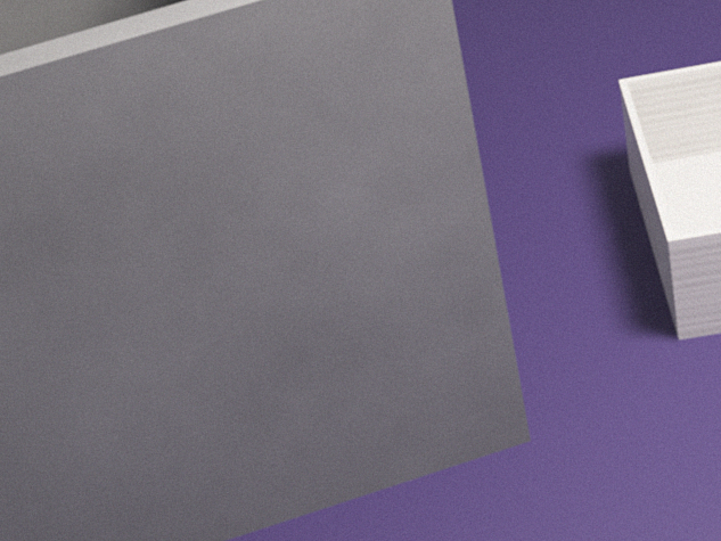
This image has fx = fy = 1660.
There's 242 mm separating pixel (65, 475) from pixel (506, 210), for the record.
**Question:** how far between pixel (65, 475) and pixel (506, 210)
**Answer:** 242 mm.

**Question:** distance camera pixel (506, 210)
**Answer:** 689 mm.

